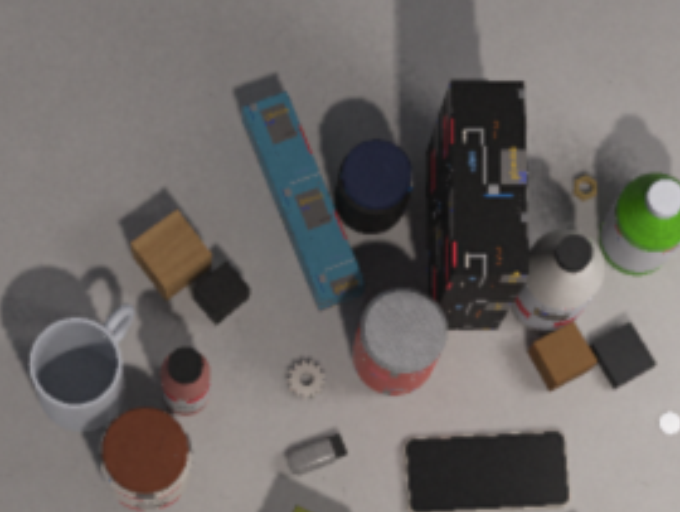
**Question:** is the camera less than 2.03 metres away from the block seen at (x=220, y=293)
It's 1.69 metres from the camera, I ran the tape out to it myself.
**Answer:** Yes.

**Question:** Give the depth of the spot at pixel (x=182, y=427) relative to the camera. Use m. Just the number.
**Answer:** 1.63

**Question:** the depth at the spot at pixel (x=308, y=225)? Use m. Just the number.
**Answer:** 1.7

